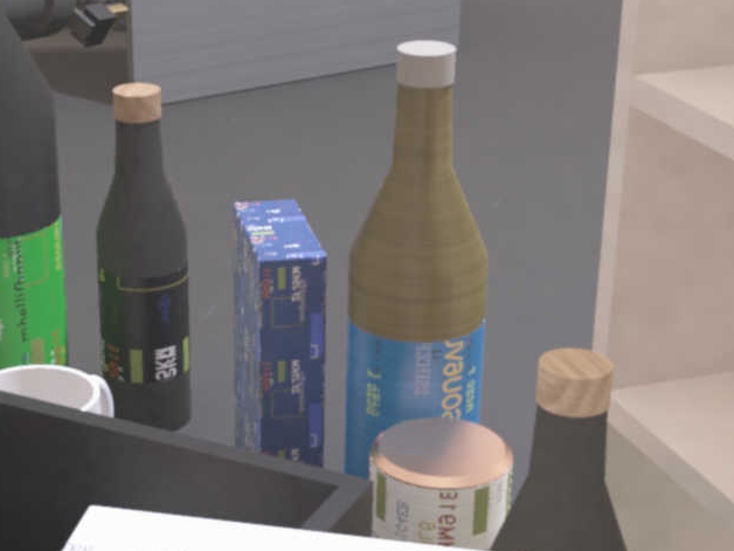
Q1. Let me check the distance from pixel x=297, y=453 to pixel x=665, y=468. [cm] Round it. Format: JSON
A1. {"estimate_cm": 28}

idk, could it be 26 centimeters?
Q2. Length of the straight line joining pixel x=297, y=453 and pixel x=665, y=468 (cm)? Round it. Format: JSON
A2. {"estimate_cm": 28}

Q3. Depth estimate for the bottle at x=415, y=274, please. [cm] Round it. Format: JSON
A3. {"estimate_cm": 90}

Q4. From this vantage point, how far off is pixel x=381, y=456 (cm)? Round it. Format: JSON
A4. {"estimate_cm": 88}

